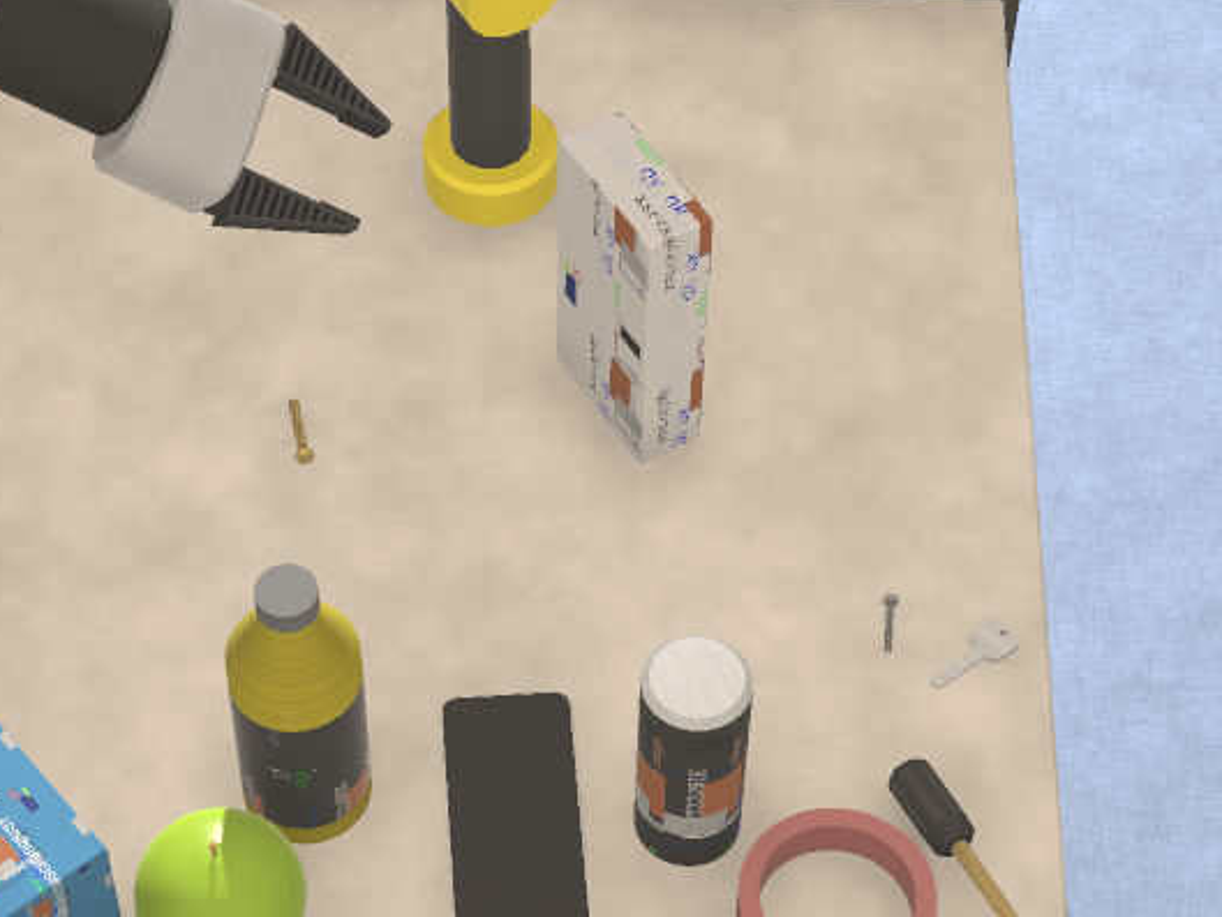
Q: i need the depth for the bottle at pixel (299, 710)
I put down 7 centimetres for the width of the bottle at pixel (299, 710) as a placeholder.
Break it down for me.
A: Physical size ≈ 6.4 cm
Edges: (231, 711), (364, 695)
Size in the image = √((364 − 231)² + (711 − 695)²) = 134 px
Focal length ≈ 3200 px
Distance = focal length × physical size / size in the image = 3200 × 6.4 / 134 = 152.8 cm
